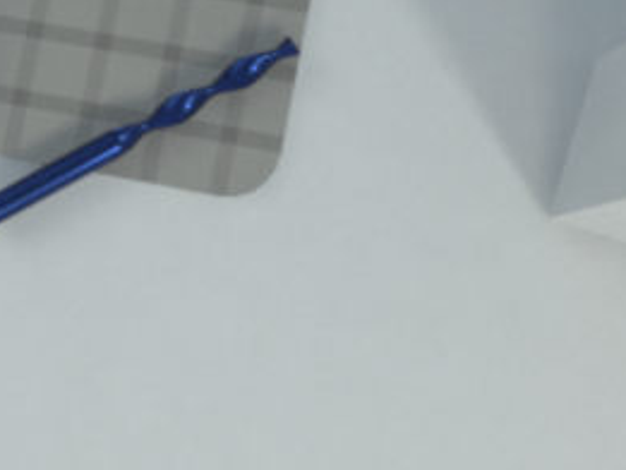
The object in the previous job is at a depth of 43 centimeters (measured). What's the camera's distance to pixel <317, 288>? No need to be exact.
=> The depth is 18 centimeters.
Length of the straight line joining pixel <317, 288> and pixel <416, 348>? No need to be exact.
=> Straight line: 2 centimeters.
